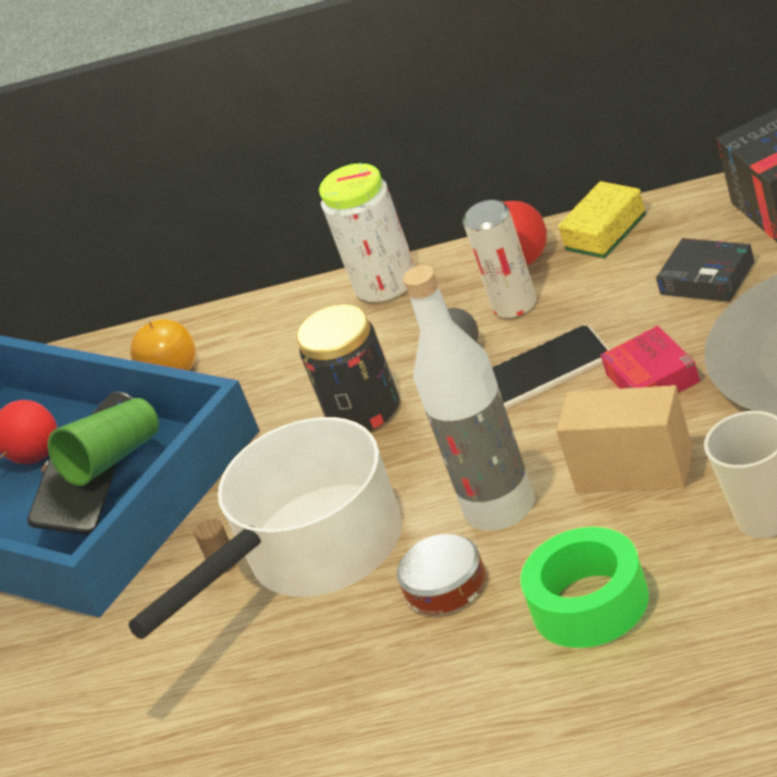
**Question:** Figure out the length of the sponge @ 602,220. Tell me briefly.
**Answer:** 0.1 meters end to end.

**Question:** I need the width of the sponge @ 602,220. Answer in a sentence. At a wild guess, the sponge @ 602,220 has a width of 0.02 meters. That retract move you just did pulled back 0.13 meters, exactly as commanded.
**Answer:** It measures about 0.07 meters.

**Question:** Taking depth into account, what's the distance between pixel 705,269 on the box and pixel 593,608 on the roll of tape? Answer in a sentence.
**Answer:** It comes to 0.54 meters.

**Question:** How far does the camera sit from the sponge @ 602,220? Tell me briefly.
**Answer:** Looks like 2.55 meters.

